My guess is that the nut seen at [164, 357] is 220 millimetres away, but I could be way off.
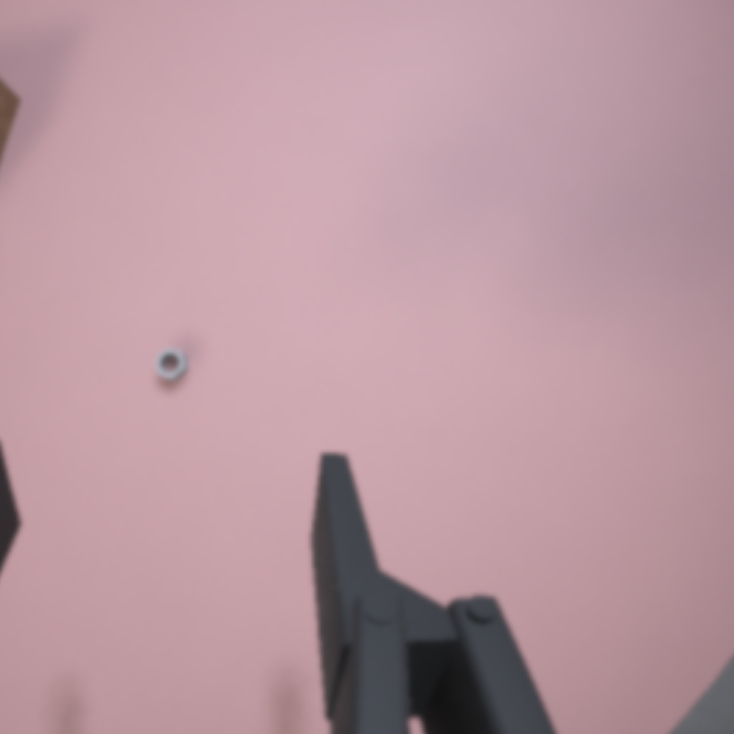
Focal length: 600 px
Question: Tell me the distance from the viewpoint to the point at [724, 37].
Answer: 216 millimetres.

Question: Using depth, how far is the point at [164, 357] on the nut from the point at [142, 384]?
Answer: 13 millimetres.

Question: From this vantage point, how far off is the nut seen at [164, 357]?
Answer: 193 millimetres.

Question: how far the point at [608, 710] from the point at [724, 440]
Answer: 98 millimetres.

